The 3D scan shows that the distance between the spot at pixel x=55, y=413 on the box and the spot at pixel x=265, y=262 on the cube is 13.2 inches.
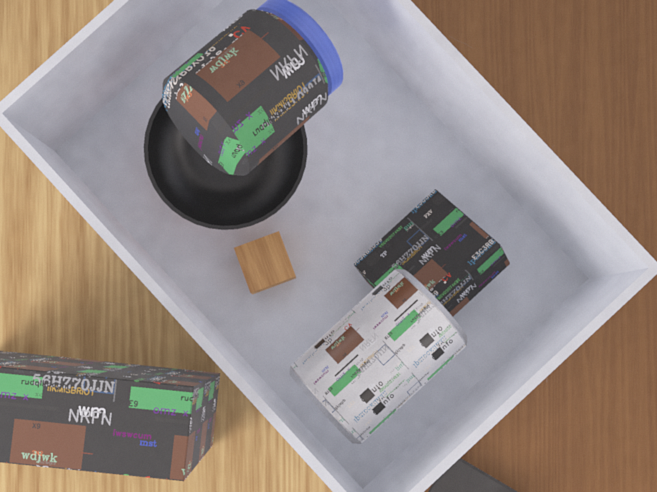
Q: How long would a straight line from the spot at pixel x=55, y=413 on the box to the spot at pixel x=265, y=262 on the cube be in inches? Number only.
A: 13.2
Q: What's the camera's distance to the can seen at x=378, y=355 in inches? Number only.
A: 43.6
